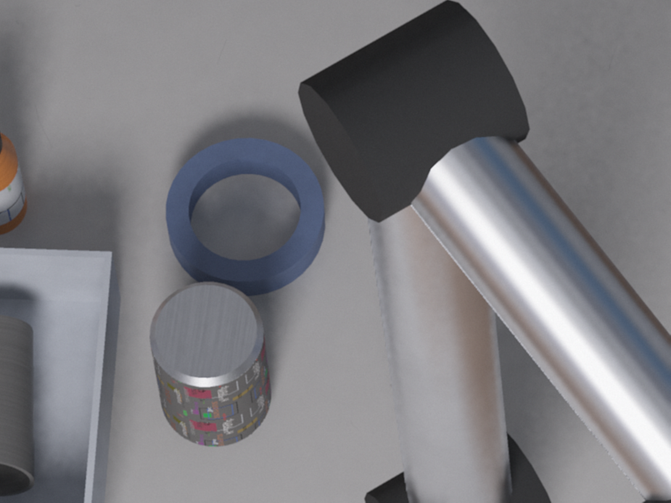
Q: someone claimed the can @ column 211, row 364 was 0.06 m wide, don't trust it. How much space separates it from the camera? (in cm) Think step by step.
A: True span ~ 7.3 cm
Edges: (155, 371), (266, 357)
Span in the image = sqrt((266 - 155)**2 + (371 - 357)**2) = 112 px
Focal length ~ 4570 px
Depth = focal length * true span / span in the image = 4570 * 7.3 / 112 = 297.9 cm
